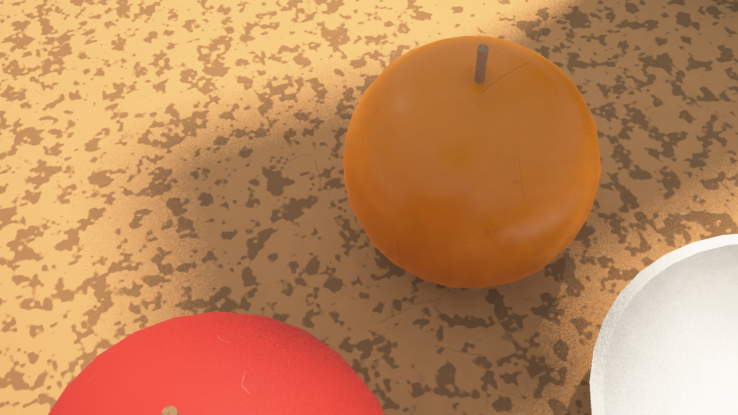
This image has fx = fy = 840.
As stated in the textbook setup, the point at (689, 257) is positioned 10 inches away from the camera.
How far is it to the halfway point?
5 inches
